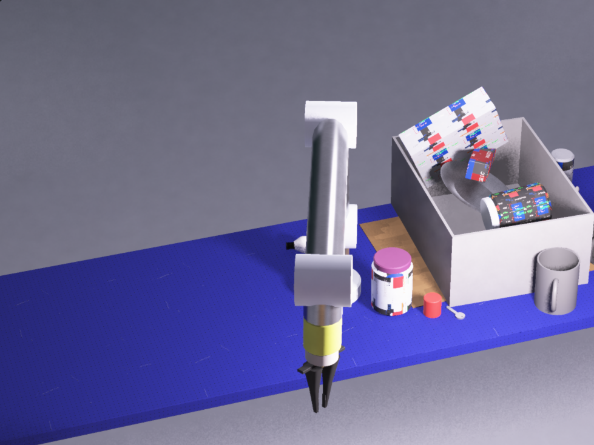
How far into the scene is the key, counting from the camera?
11.9 feet.
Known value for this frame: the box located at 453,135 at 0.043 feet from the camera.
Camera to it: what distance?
About 12.2 feet, going by the photo. Is 0.043 feet a typo?
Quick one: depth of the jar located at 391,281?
11.7 feet.
